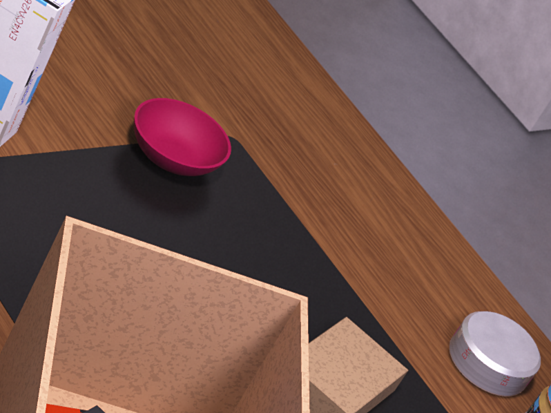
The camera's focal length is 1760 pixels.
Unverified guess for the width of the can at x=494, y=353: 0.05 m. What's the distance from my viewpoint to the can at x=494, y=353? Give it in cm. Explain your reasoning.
True size ≈ 8.3 cm
Opposite edges: (458, 328), (530, 379)
Apparent size = √((530 - 458)² + (379 - 328)²) = 88 px
Depth = focal length · true size / apparent size = 1760 · 8.3 / 88 = 166.0 cm
